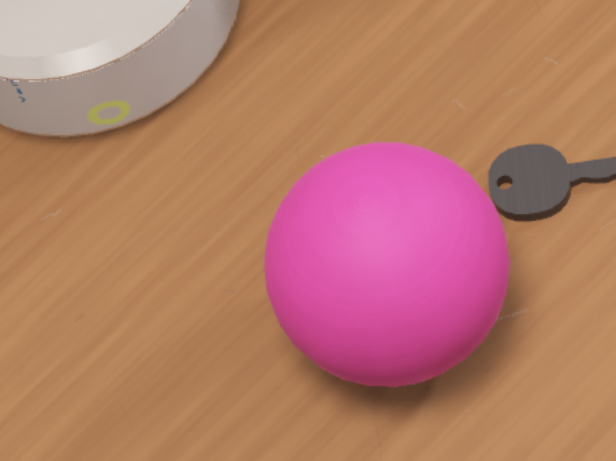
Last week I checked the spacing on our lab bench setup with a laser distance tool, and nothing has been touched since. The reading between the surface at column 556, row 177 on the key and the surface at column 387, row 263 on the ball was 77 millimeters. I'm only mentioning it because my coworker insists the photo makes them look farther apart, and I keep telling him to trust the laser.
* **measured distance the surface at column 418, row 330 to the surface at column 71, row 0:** 137 millimeters
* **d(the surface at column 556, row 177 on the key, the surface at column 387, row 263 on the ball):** 77 millimeters
